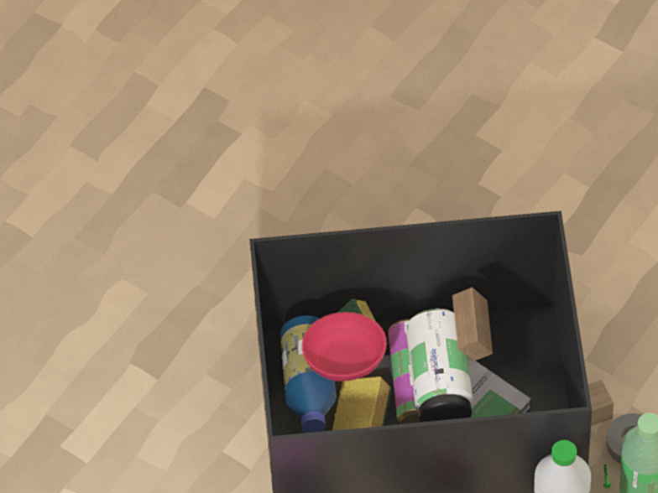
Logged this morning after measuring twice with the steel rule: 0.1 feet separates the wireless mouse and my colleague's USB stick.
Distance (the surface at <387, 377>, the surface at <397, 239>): 0.6 feet
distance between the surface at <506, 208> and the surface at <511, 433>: 1.6 feet
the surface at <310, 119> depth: 16.2 feet
